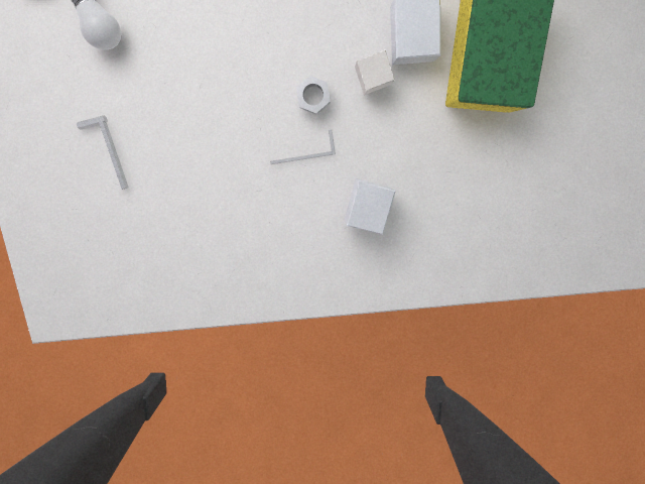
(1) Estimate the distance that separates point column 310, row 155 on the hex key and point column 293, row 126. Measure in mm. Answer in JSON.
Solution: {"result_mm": 29}
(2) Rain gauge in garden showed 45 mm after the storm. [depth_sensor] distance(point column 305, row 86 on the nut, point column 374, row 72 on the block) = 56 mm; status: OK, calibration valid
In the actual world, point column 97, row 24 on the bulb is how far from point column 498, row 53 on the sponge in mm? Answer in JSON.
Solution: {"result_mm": 302}
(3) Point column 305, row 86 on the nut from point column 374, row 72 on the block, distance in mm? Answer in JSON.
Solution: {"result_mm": 56}
